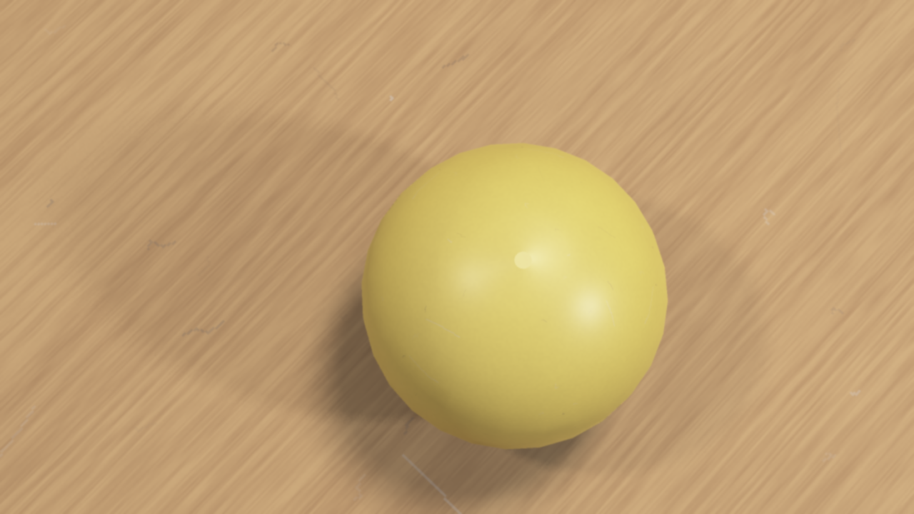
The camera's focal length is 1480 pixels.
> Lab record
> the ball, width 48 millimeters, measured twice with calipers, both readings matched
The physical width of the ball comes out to 48 millimeters.
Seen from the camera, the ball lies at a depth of 218 millimeters.
